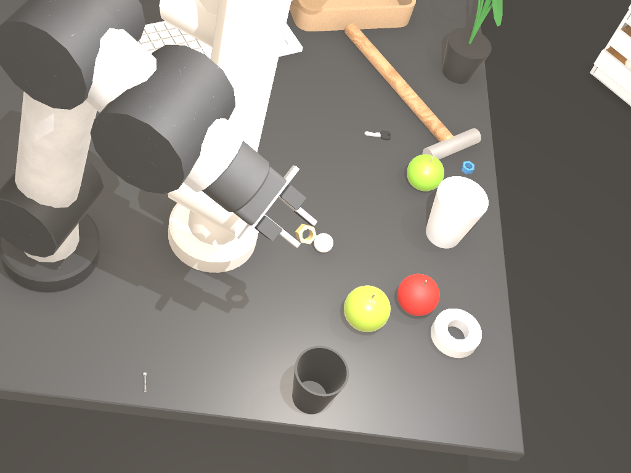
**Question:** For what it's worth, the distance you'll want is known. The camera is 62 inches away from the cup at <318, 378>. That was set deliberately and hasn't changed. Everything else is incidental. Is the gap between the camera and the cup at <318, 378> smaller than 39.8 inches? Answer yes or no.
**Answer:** No

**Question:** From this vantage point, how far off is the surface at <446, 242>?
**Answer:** 71.3 inches from the camera.

